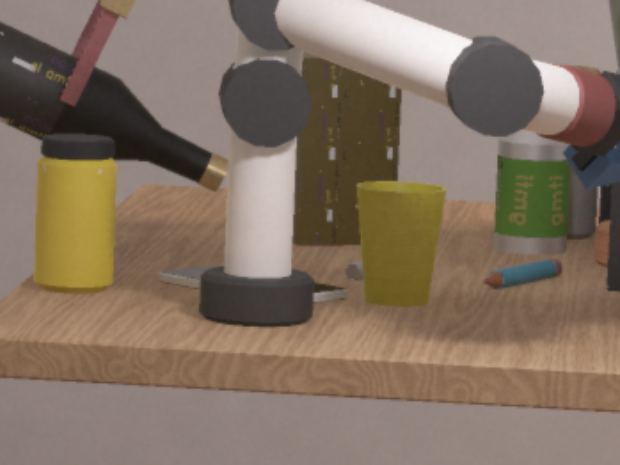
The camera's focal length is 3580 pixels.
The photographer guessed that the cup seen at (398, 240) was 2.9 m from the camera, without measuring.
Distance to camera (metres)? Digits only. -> 2.8
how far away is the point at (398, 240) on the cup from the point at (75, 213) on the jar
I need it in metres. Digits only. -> 0.25
